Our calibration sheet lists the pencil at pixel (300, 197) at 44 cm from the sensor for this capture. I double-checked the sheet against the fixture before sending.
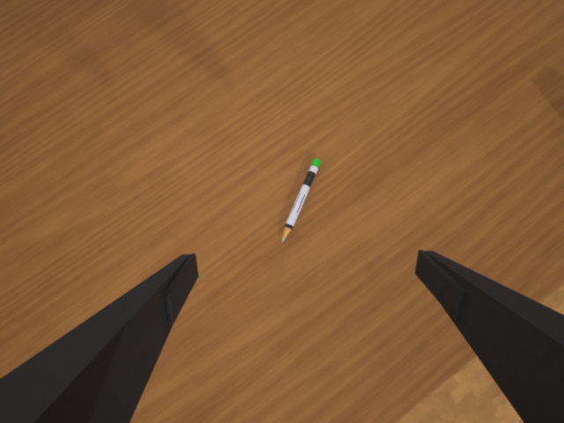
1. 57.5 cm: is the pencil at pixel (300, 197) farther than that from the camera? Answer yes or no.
no
